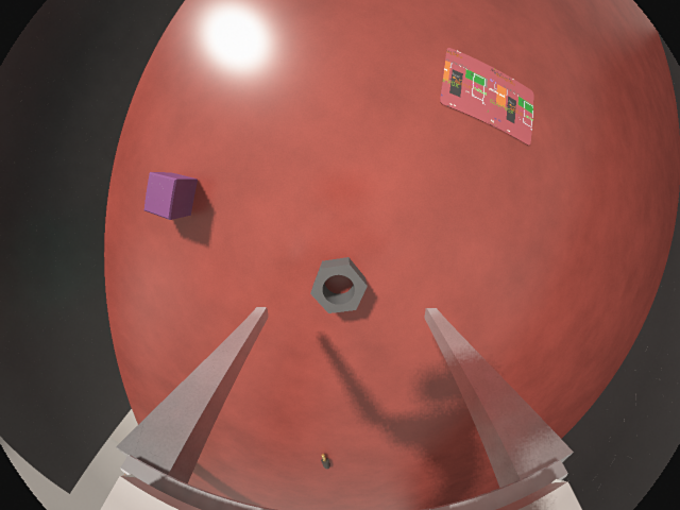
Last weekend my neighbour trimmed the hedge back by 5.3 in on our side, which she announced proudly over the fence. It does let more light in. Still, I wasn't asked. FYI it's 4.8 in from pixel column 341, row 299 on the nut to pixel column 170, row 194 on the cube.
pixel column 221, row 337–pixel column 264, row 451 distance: 7 in
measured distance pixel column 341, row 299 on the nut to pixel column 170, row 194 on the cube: 4.8 in
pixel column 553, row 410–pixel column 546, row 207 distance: 12.7 in
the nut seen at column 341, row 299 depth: 5.8 in
